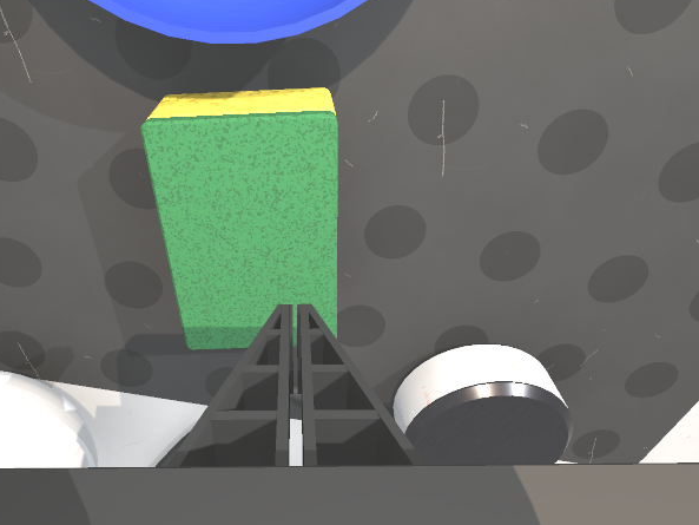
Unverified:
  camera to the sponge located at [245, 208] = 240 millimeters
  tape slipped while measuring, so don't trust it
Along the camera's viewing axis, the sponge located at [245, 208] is 176 millimeters out.
